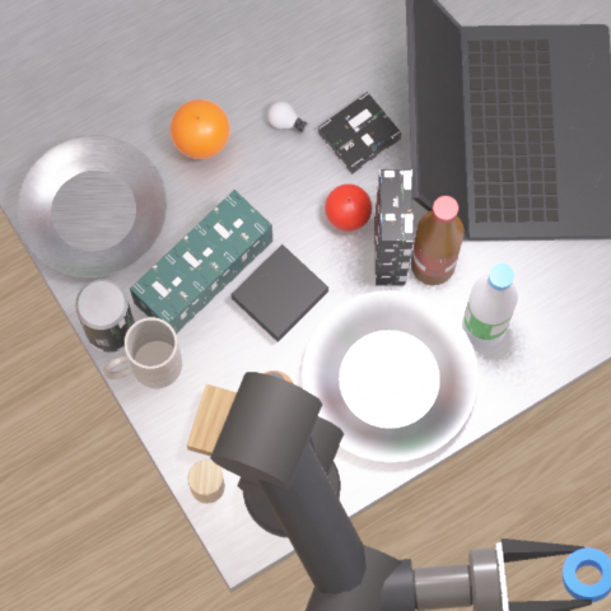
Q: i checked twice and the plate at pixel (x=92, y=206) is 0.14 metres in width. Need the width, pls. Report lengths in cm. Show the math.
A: Physical span = 14.0 cm (as stated)
No estimate is needed, so the answer is 14.0 cm.
